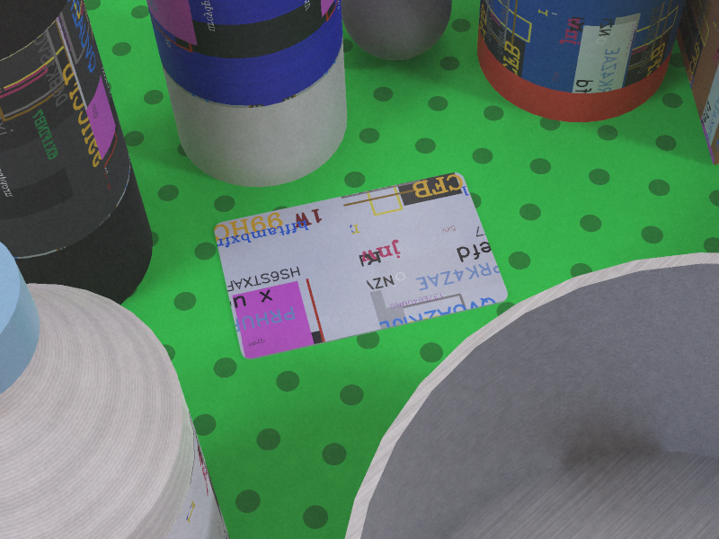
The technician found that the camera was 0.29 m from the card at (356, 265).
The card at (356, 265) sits 0.29 m from the camera.
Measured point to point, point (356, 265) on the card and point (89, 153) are 0.074 m apart.
